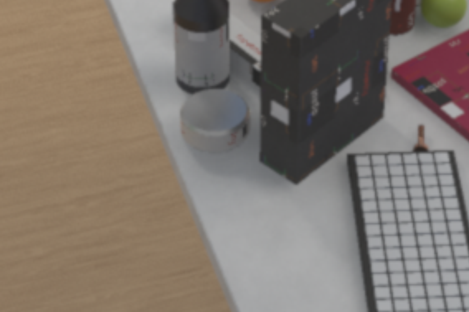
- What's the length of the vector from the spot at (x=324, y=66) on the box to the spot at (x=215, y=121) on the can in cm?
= 18
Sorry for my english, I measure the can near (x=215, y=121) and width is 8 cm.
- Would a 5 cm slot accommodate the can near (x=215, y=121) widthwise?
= no
